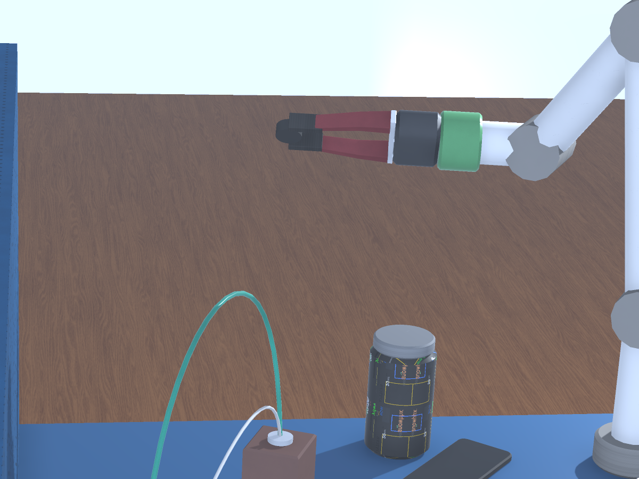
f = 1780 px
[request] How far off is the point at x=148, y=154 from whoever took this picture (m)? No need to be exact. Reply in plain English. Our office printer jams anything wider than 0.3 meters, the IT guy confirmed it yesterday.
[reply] The point at x=148, y=154 has a depth from the camera of 5.6 meters.
